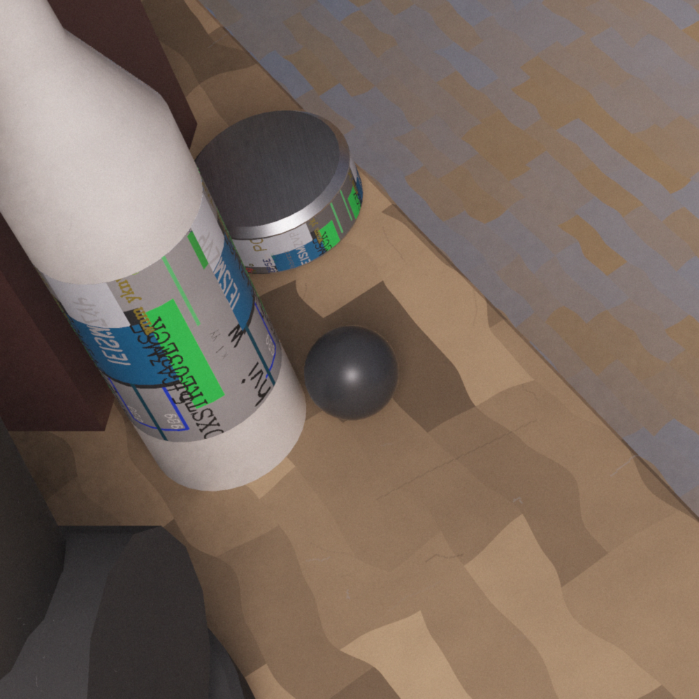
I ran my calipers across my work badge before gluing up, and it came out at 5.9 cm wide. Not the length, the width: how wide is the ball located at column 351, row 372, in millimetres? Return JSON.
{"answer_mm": 42}
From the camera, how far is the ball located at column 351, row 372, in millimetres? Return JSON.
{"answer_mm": 751}
